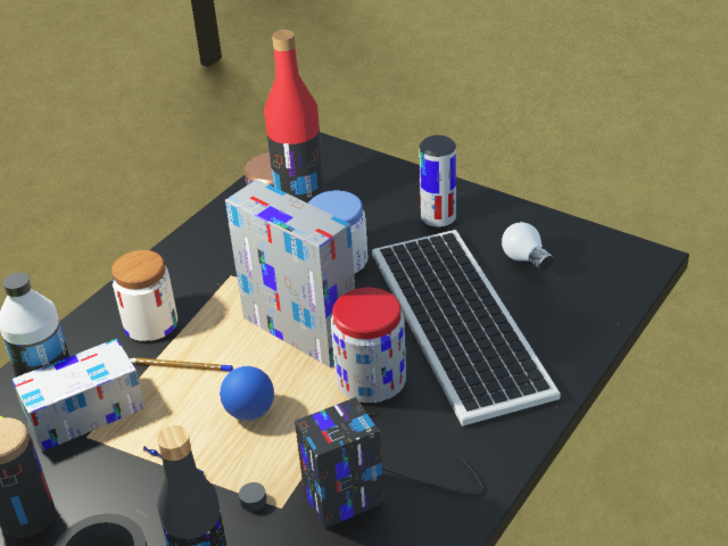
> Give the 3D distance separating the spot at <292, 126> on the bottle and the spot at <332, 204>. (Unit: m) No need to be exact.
Between the spot at <292, 126> on the bottle and the spot at <332, 204>, the distance is 0.12 m.
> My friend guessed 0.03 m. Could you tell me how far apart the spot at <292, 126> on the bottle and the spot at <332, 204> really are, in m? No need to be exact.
Measured point to point, the spot at <292, 126> on the bottle and the spot at <332, 204> are 0.12 m apart.
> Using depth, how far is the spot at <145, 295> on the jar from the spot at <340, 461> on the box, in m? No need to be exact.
The 3D distance between the spot at <145, 295> on the jar and the spot at <340, 461> on the box comes to 0.4 m.
